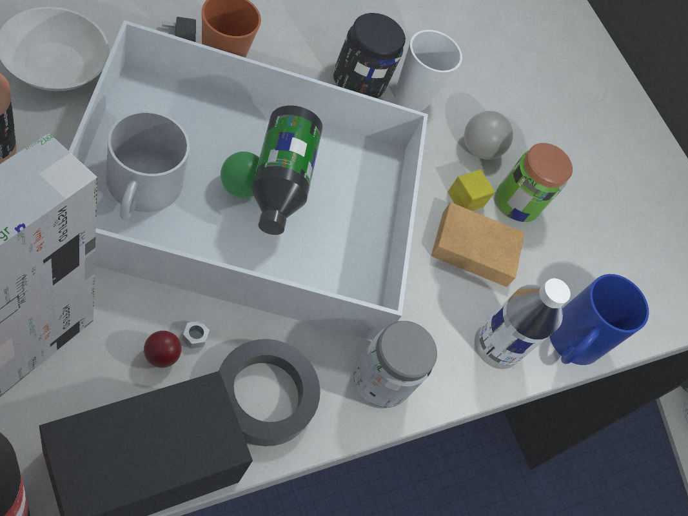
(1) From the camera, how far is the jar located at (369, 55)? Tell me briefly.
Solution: 107.9 centimetres, roughly.
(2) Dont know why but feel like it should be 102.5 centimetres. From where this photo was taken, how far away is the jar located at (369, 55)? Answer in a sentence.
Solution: The depth is 107.9 centimetres.
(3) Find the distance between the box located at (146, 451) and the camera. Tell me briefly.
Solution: 76 centimetres from the camera.
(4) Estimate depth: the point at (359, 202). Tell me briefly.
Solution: Approximately 106.7 centimetres.
